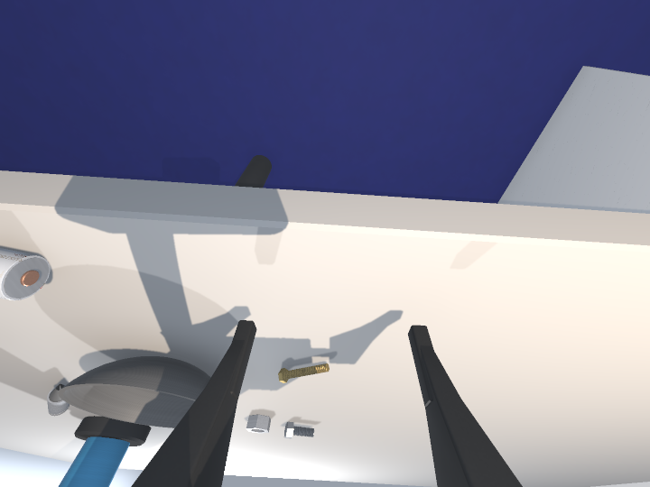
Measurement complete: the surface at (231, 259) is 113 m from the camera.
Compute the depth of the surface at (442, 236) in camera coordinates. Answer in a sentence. The depth is 100 millimetres.
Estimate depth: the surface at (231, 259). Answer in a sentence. It looks closer to 113 millimetres, so I'd double-check that 113 m.
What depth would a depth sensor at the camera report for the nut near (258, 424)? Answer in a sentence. Its depth is about 290 millimetres.
